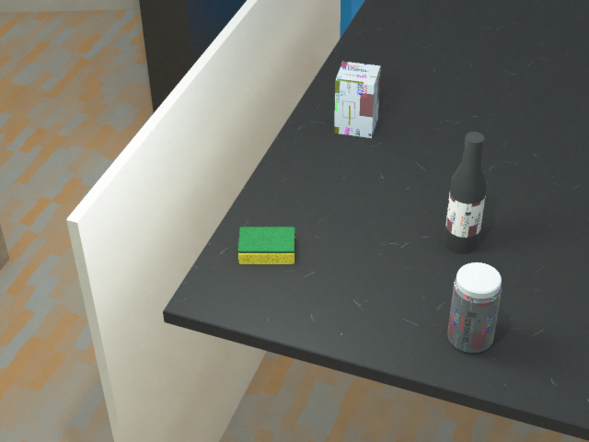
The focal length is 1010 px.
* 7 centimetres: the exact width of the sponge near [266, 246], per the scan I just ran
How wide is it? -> 7 centimetres
